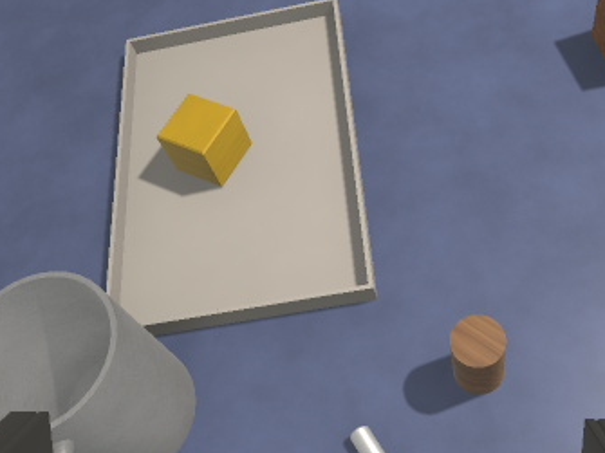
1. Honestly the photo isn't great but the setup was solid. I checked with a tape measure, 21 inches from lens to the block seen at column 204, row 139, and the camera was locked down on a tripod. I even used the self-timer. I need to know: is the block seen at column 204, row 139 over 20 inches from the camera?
Yes.
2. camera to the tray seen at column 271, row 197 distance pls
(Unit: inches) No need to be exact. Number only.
22
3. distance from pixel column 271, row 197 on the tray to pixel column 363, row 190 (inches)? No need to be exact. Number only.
3
